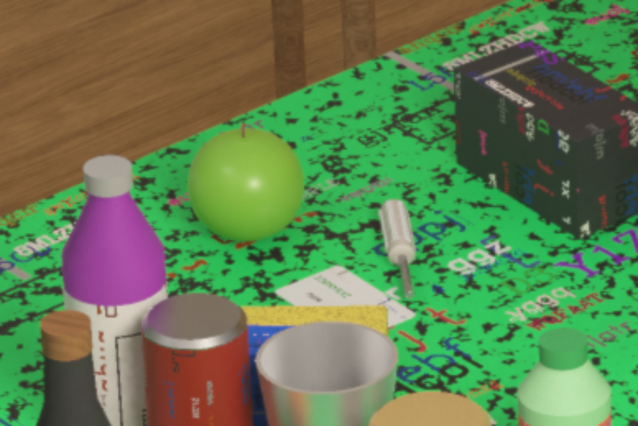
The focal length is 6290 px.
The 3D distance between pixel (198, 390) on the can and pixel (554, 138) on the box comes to 42 cm.
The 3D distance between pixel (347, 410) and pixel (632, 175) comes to 43 cm.
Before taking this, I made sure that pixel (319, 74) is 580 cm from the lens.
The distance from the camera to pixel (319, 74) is 580 cm.
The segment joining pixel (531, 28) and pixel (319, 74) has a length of 137 cm.
